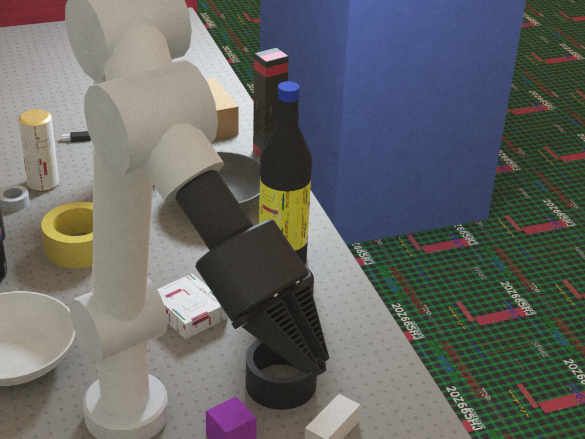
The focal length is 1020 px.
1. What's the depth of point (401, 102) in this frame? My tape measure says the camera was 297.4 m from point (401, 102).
I think there's been a mix-up: it looks like 297.4 centimeters, not 297.4 m.
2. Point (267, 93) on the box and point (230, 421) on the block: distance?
~69.6 centimeters
